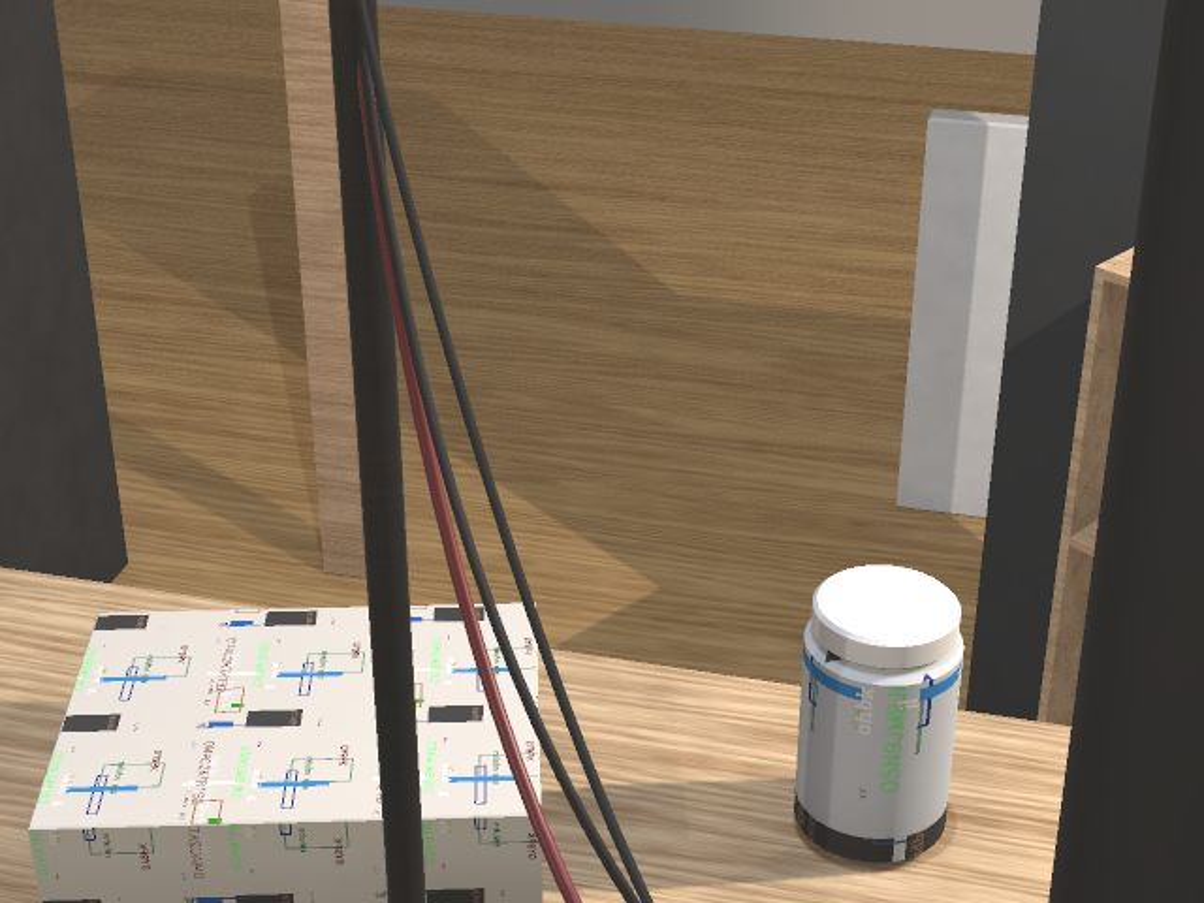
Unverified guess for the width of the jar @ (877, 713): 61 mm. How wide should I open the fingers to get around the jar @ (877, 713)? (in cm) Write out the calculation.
Distance from the camera ≈ 87.7 cm
Opposite edges: (799, 709), (953, 718)
Span in pixels = √((953 − 799)² + (718 − 709)²) = 154 px
Focal length ≈ 2000 px
Physical span = distance from the camera × span in pixels / focal length = 87.7 × 154 / 2000 = 6.8 cm
